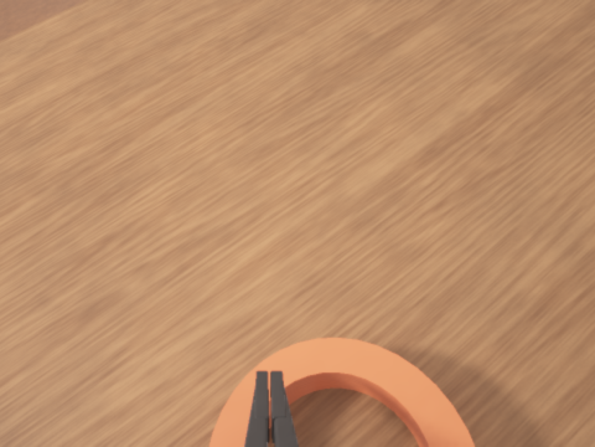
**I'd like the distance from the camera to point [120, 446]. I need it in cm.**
about 19.5 cm

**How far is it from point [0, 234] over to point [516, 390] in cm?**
about 37.9 cm

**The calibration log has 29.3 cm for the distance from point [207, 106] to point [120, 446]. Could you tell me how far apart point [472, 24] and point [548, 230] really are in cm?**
about 24.3 cm

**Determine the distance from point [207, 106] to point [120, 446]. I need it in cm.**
29.3 cm

